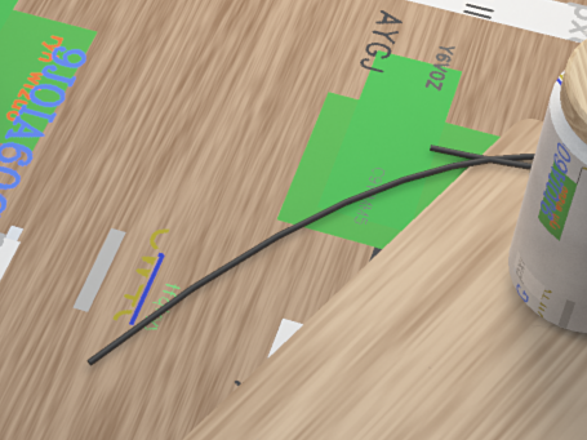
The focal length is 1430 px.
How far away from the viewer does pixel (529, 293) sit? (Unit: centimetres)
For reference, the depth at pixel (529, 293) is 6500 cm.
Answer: 6500 cm can't be right. It looks like about 69.3 cm.
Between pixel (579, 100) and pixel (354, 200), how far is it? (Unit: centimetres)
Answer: Roughly 17.4 cm.
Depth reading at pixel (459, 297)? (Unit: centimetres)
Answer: 70.9 cm, roughly.
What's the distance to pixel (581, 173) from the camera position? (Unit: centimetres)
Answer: It's 60.6 cm away.
